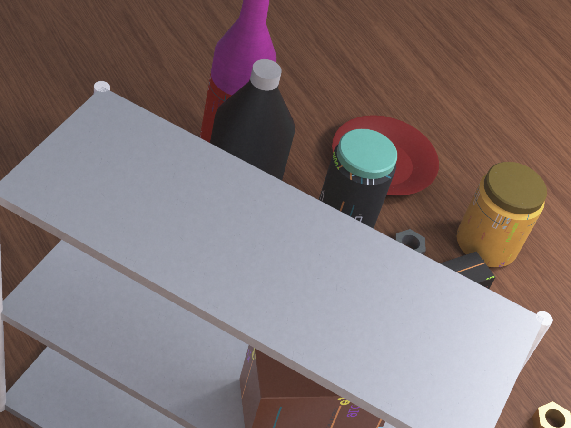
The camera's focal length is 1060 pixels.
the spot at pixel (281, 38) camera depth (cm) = 160.4
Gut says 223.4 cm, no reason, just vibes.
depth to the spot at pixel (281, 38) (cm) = 160.4
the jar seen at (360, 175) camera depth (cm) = 124.6
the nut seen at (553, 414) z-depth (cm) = 123.6
